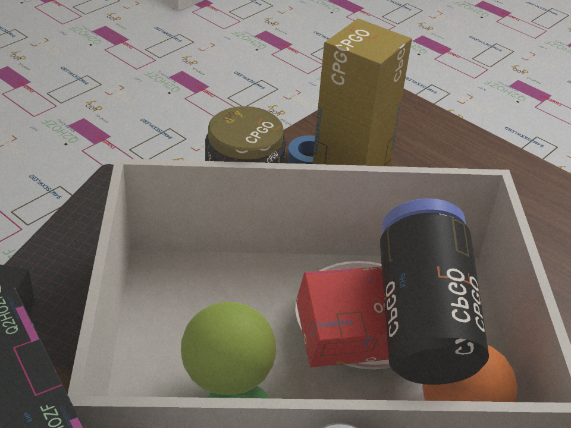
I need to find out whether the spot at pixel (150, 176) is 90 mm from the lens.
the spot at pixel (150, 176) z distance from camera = 873 mm
